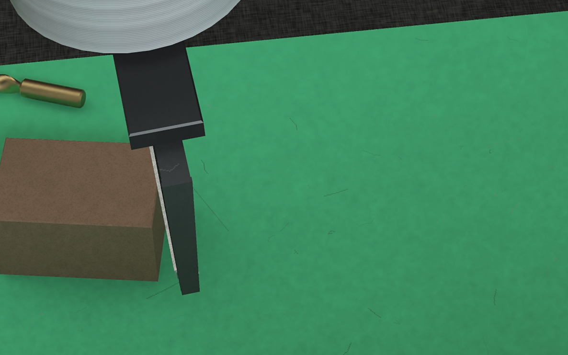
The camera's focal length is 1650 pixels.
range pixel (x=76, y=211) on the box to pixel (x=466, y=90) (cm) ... 26.6
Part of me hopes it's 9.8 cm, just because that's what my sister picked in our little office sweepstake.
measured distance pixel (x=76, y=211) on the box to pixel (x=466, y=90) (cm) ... 26.6
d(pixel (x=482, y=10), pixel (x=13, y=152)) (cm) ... 140
